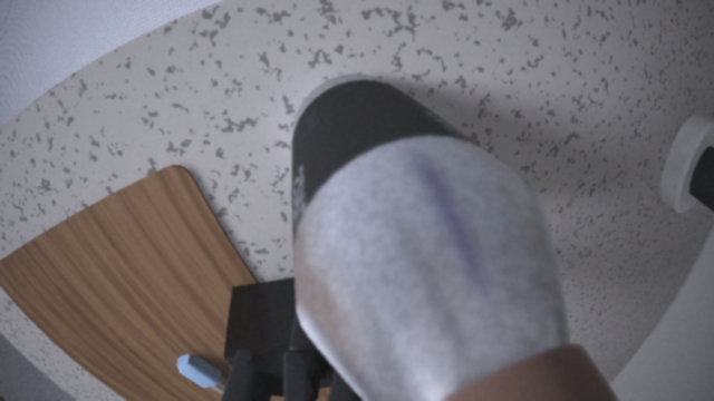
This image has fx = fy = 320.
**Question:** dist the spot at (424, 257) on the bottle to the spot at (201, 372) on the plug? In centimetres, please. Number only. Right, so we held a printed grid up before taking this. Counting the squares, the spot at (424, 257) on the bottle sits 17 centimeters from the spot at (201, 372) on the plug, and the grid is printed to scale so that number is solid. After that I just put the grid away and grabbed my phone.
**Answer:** 17

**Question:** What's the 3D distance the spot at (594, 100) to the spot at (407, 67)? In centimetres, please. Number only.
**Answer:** 9.4

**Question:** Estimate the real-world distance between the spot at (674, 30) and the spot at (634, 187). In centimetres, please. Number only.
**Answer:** 10.2

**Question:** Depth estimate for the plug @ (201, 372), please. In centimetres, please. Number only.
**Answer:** 14.5

